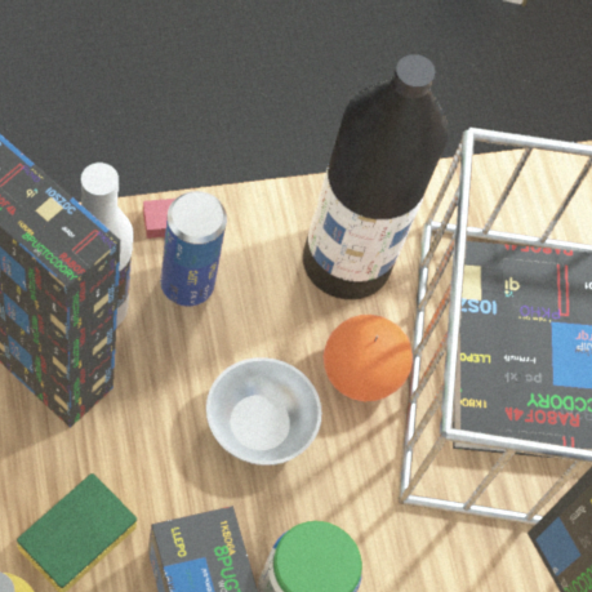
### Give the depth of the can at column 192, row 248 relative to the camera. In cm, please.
The can at column 192, row 248 sits about 126 centimeters away.

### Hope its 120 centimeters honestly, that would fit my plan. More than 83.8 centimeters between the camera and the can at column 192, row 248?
yes

